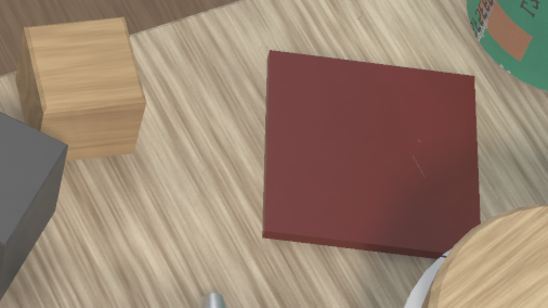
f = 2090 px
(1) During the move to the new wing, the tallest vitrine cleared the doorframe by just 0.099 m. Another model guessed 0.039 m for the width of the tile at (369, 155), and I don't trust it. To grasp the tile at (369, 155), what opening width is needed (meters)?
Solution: 0.071 m
